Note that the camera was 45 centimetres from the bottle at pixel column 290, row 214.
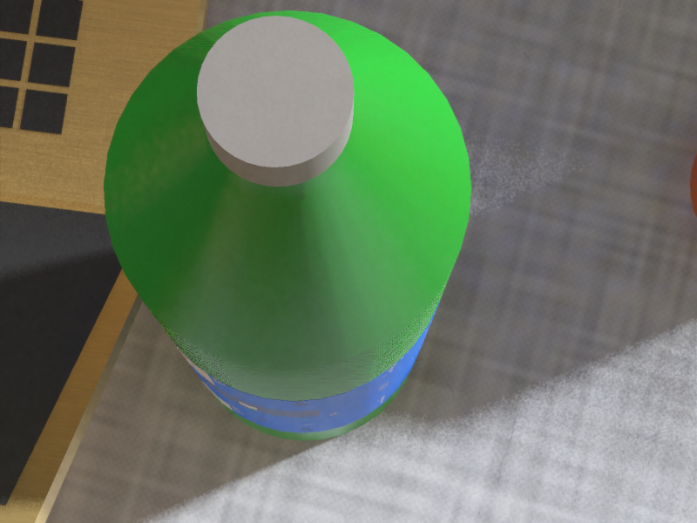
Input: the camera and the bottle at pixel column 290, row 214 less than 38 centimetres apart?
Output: Nope.
